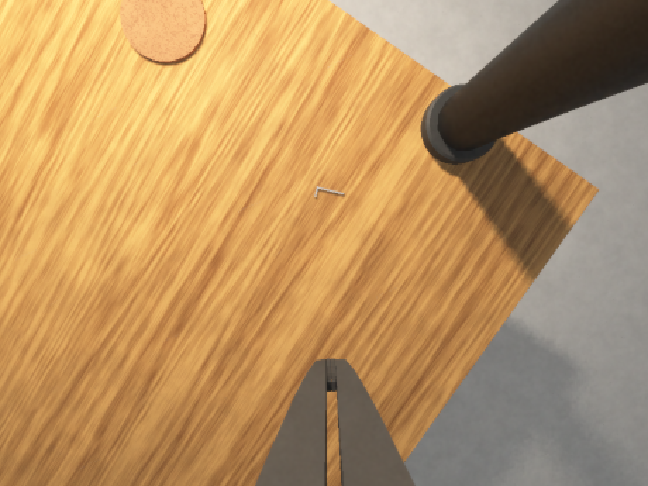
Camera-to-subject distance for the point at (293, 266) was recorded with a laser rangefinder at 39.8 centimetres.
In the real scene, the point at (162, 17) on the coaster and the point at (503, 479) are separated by 221.3 centimetres, point to point.
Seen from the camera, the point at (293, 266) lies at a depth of 39.8 centimetres.
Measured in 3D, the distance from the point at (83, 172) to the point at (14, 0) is 25 centimetres.
